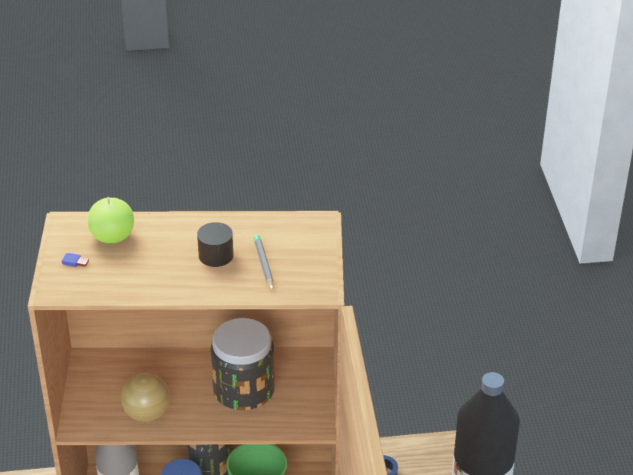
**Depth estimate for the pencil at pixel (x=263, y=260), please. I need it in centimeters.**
189

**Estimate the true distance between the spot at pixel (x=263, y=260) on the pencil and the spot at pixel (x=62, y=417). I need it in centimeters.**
39

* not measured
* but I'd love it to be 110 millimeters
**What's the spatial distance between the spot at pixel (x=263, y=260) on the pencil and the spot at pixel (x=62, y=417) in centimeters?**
39

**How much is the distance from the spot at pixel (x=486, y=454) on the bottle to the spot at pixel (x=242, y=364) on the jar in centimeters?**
37

